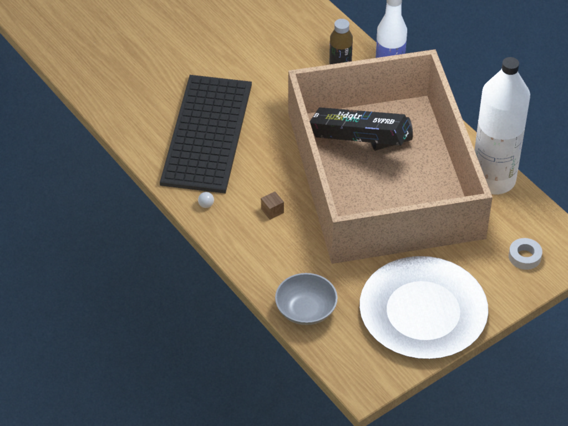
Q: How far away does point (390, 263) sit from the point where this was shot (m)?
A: About 2.95 metres.
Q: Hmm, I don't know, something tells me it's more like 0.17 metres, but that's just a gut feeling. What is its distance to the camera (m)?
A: About 2.95 metres.
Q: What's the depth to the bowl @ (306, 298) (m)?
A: About 2.91 metres.
